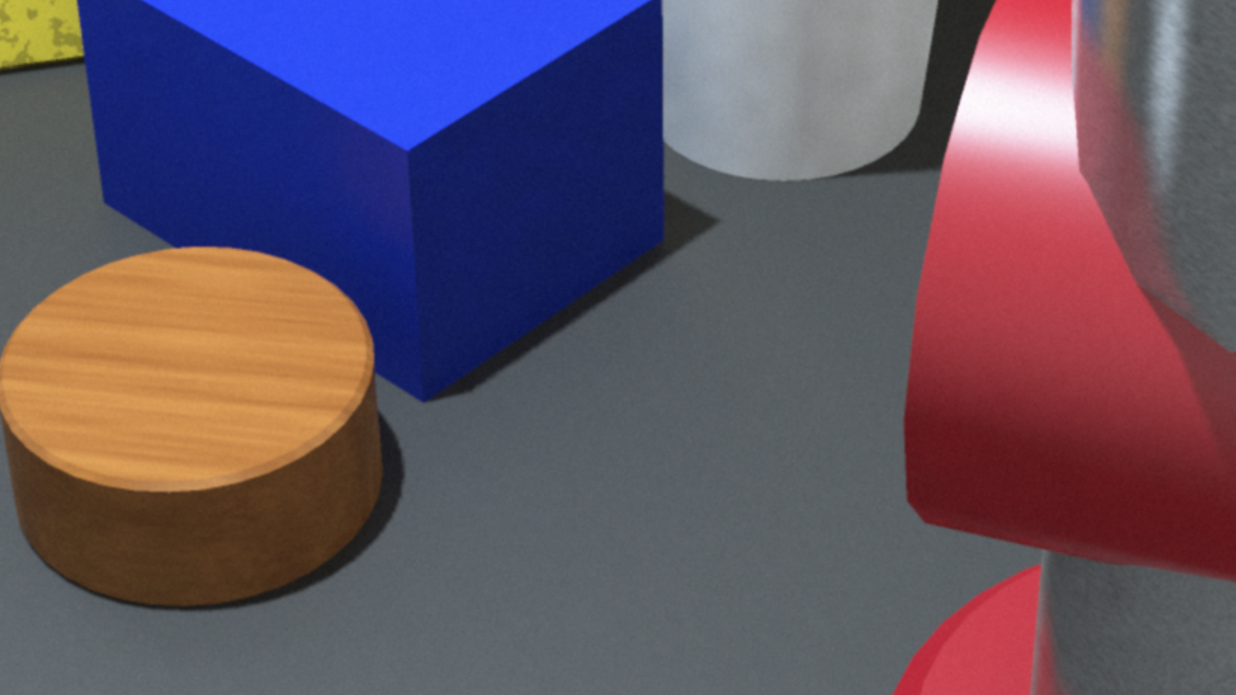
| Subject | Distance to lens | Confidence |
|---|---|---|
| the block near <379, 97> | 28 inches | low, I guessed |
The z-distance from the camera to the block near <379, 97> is 20.2 inches.
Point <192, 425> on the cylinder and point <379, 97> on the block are 2.3 inches apart.
